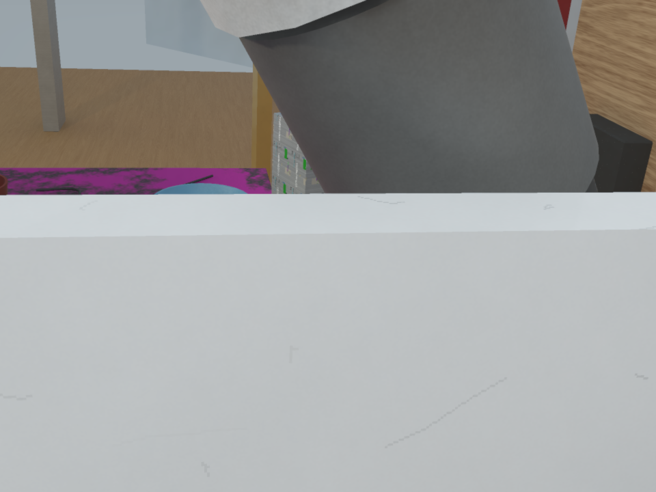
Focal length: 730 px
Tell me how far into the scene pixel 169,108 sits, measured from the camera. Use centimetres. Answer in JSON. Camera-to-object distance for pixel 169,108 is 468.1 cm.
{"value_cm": 468.1}

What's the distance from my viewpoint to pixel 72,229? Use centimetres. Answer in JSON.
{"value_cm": 13.6}

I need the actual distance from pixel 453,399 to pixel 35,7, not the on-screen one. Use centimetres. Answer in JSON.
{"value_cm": 413.3}

